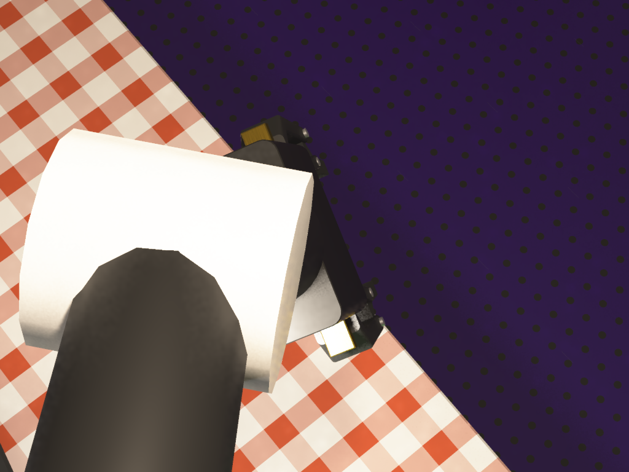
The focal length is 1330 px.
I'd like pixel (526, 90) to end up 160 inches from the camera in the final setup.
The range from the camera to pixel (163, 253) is 15 inches.
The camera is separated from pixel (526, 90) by 84 inches.
